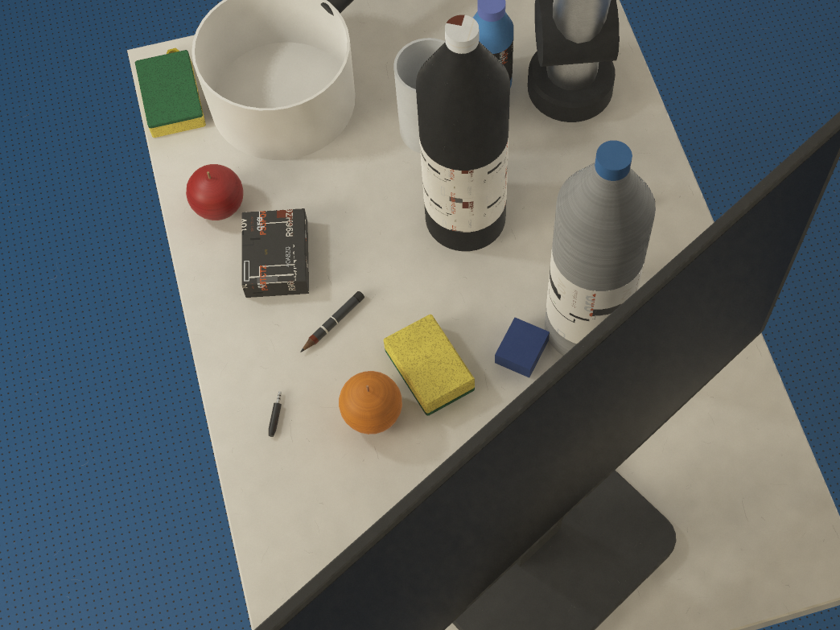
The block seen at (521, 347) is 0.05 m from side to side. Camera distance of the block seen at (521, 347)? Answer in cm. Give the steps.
Actual size = 5.0 cm (your figure)
Edge pixels: (504, 338), (540, 356)
Size in pixels = √((540 − 504)² + (356 − 338)²) = 40 px
Focal length ≈ 1300 px
Distance from the camera = focal length × actual size / size in pixels = 1300 × 5.0 / 40 = 162.5 cm
